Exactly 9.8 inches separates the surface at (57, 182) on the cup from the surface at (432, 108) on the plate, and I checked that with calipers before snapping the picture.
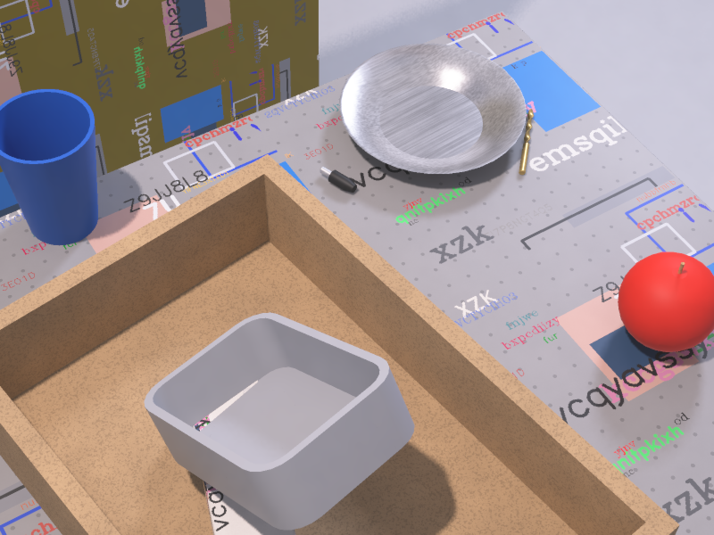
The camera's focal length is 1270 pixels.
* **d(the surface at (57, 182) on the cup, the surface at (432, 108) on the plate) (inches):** 9.8
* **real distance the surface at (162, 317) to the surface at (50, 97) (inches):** 5.4
